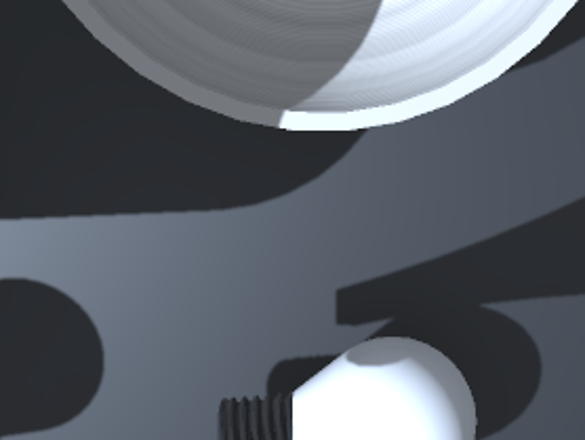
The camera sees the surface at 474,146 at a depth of 186 mm.
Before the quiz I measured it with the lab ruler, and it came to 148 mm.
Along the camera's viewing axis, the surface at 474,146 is 148 mm out.
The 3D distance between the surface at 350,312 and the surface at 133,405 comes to 39 mm.
